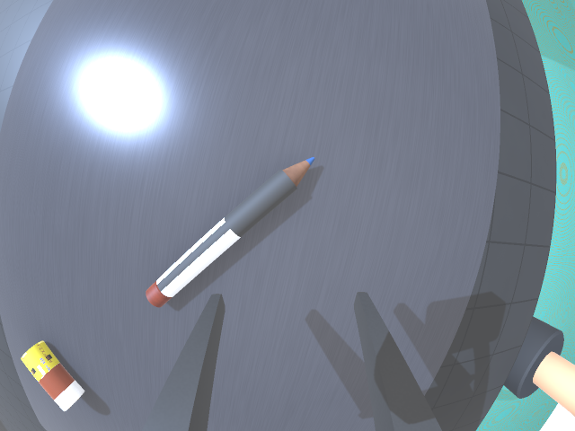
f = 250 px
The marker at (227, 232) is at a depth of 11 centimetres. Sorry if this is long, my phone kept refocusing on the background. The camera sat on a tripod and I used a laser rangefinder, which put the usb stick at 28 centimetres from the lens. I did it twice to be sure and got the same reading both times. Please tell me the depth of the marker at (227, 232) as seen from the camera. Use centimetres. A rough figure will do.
According to the information above, 11 centimetres.
